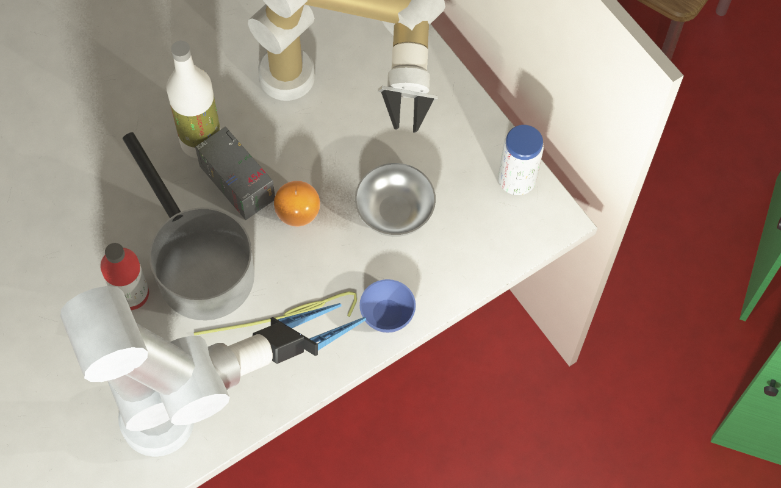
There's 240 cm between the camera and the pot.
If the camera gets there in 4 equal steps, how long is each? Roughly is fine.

60 cm

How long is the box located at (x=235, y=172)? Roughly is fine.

~15 cm

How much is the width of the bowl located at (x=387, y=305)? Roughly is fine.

~9 cm

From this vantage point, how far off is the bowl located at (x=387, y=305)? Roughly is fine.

~236 cm

